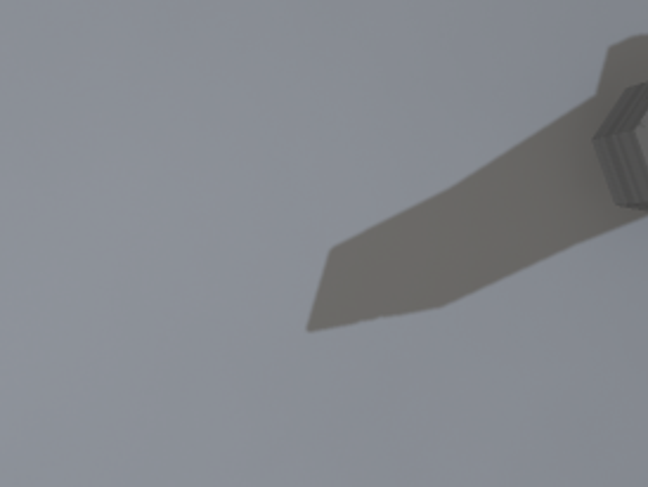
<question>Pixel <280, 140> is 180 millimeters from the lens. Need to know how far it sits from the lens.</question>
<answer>180 millimeters</answer>
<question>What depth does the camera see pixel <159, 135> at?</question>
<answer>171 millimeters</answer>
